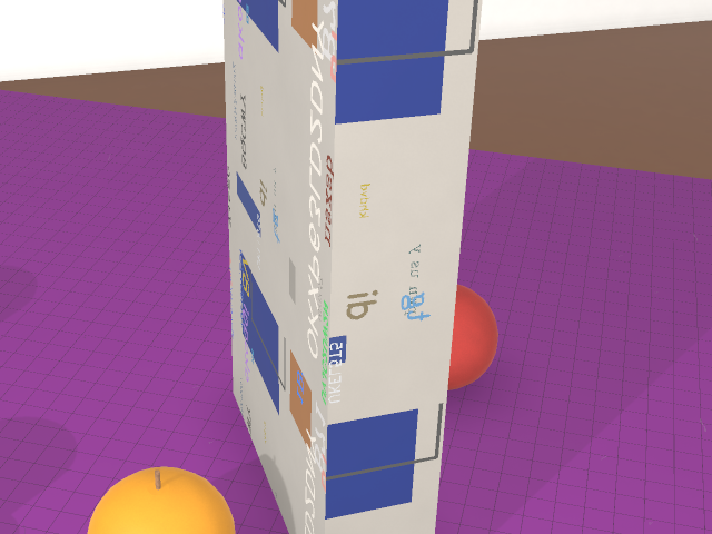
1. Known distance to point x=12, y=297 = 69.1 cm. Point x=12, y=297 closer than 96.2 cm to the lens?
Yes.
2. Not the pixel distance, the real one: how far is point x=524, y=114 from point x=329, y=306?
240.7 cm.
